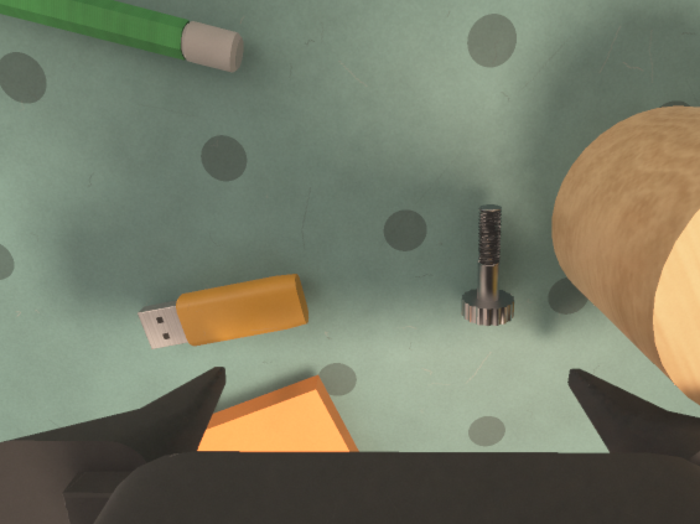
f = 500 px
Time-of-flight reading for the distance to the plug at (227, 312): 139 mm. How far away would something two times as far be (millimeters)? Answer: 278
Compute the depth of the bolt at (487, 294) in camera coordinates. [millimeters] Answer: 134
